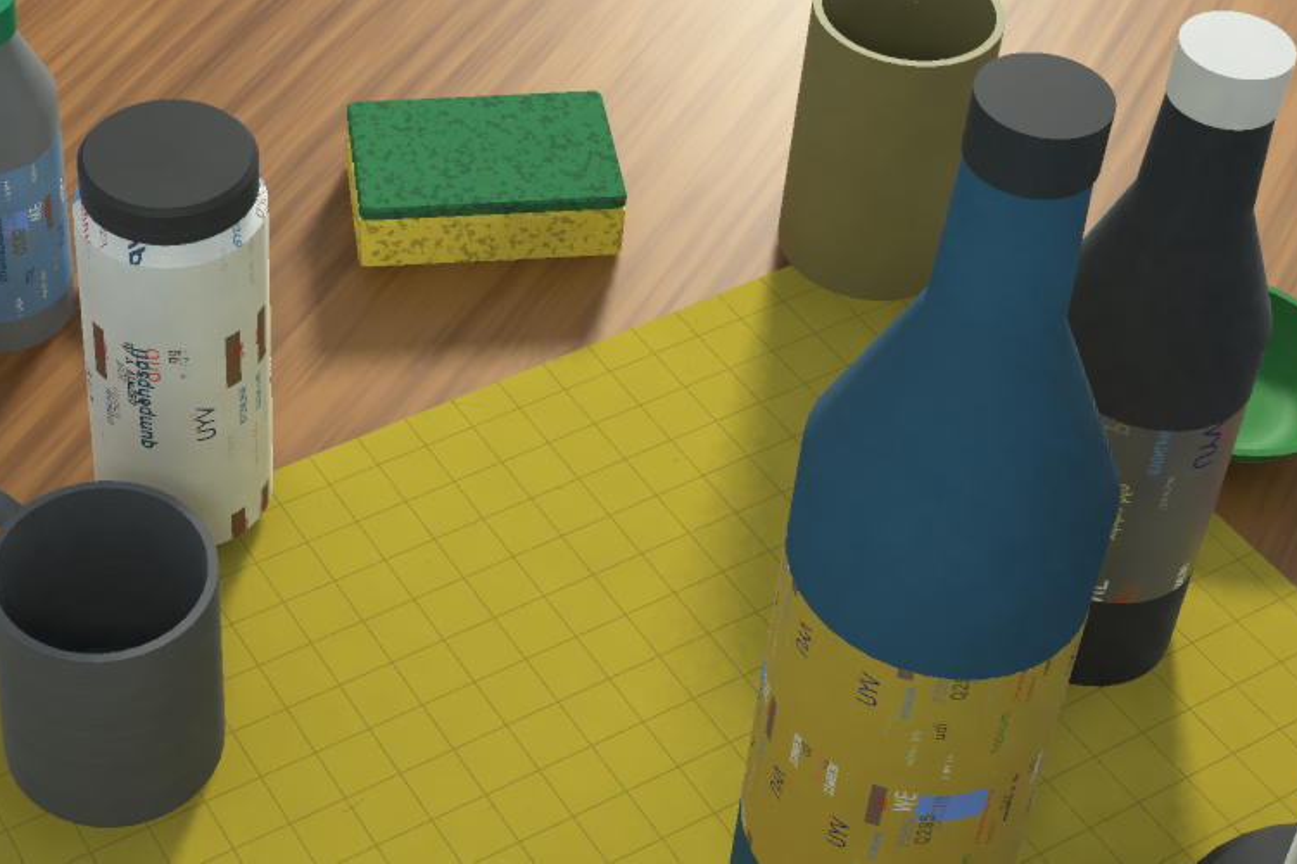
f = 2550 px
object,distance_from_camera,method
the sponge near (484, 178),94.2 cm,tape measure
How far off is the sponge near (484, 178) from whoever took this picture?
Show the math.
Distance = 94.2 cm (given)
Answer: 94.2 cm
